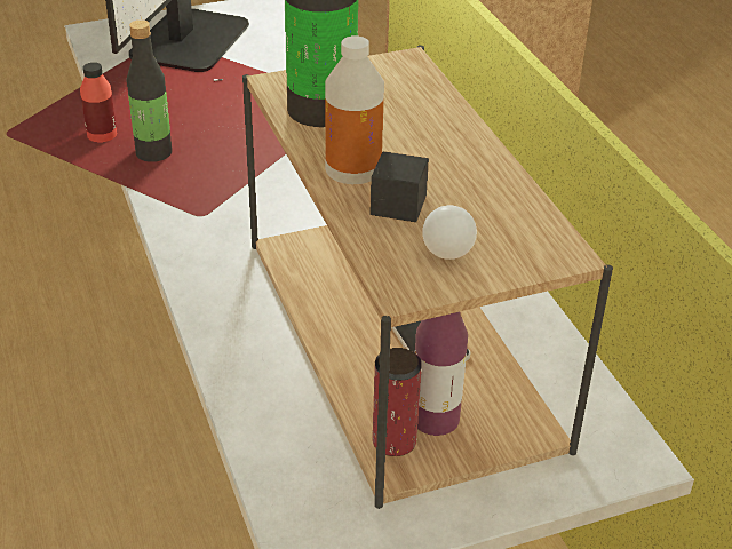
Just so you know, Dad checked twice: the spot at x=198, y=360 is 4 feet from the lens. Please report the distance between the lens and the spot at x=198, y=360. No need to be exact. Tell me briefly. 4 feet.
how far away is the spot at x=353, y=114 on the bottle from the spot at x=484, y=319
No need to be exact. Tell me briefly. Straight line: 1 foot.
